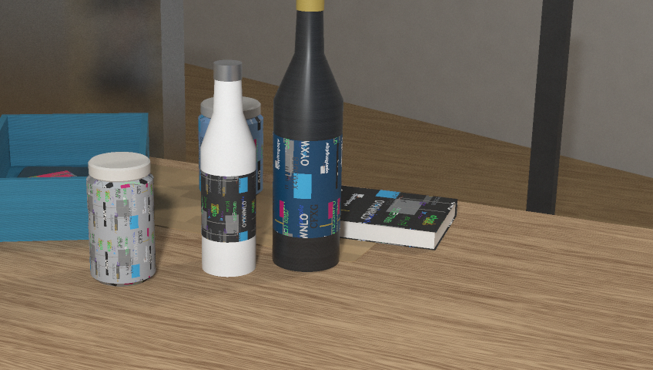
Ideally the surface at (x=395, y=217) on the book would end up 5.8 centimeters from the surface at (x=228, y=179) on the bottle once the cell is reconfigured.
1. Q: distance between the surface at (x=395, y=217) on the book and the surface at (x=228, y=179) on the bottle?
approximately 24.8 centimeters
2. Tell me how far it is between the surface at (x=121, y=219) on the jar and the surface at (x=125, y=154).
approximately 7.7 centimeters
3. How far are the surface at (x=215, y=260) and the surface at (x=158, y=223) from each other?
approximately 18.1 centimeters
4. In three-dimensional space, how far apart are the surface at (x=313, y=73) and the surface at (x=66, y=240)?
approximately 36.7 centimeters
